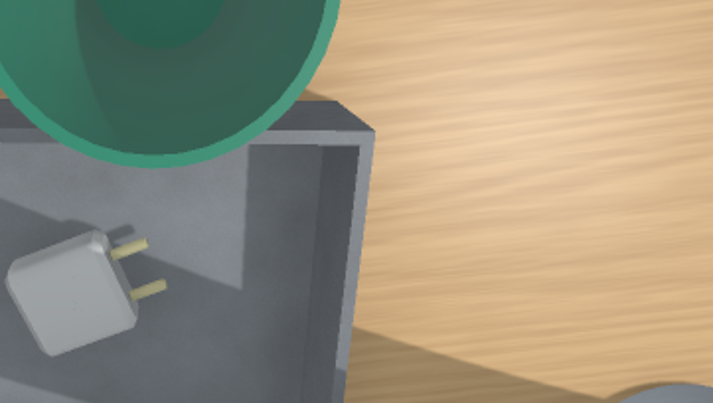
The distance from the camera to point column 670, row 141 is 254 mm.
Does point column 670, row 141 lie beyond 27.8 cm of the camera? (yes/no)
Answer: No
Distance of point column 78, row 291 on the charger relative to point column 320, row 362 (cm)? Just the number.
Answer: 8.3
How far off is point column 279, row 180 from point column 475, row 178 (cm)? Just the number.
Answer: 6.7
